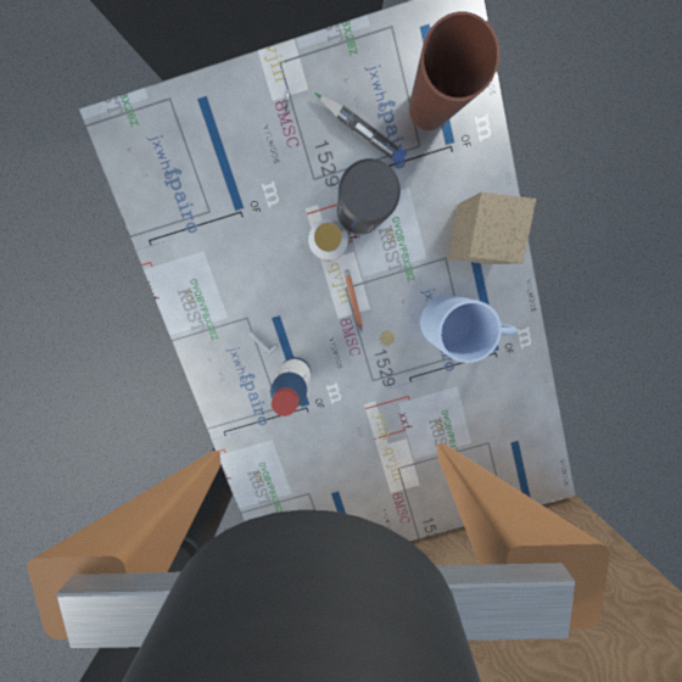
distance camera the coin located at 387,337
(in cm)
52.9 cm
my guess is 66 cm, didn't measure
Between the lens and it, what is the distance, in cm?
52.9 cm
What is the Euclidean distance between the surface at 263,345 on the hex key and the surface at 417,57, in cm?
42.7 cm
